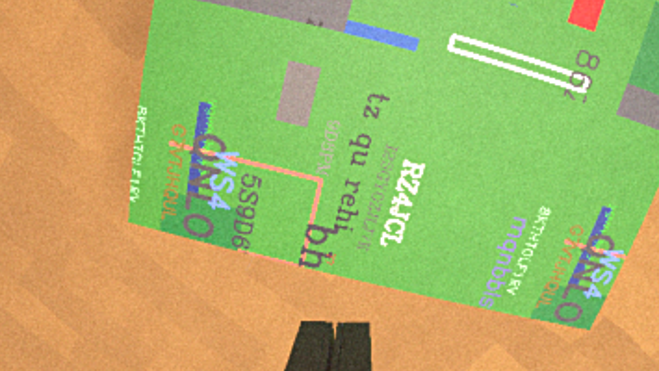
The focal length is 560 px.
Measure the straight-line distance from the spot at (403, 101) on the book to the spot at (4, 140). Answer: 16.3cm
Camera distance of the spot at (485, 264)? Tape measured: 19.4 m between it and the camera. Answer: Roughly 19.4cm. The 19.4 m figure must have the wrong number or unit.
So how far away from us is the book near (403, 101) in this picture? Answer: 17.5cm
